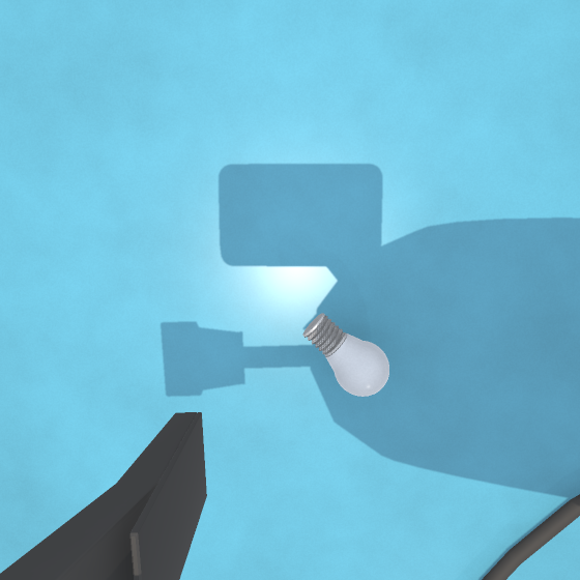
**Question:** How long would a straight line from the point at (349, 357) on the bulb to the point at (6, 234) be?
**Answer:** Roughly 167 mm in a straight line.

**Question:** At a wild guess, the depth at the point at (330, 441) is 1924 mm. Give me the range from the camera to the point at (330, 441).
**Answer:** 182 mm from the camera.

